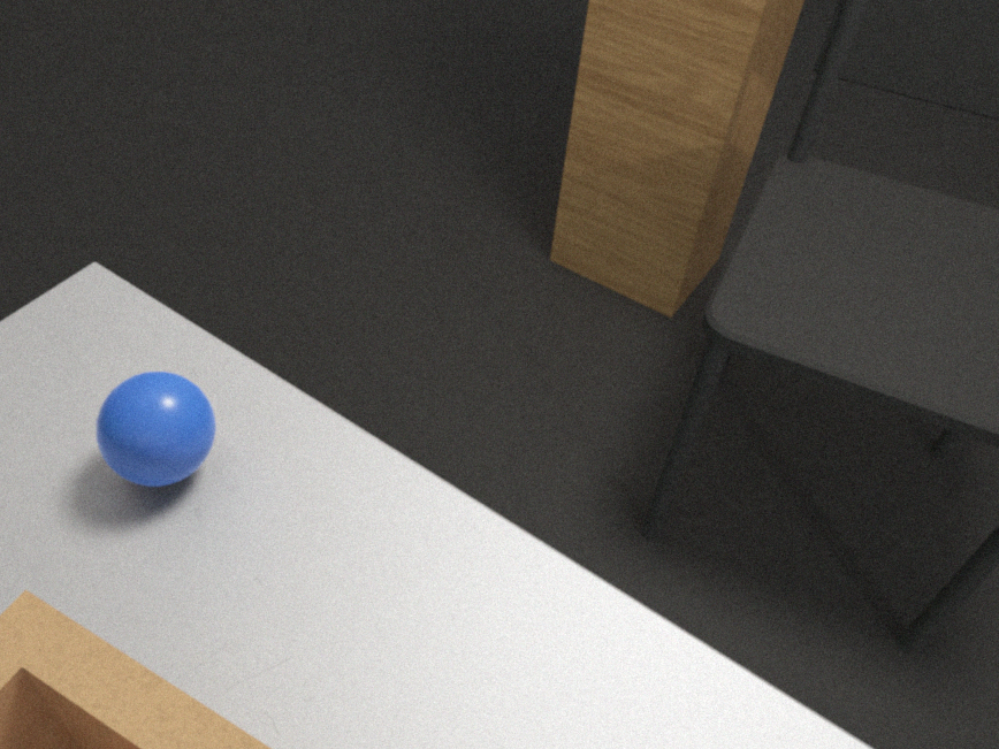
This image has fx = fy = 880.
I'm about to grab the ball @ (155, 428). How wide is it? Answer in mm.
39 mm

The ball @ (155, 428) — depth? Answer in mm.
Maybe 290 mm.

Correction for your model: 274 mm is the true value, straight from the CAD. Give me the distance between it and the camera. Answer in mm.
Based on your figure, 274 mm.

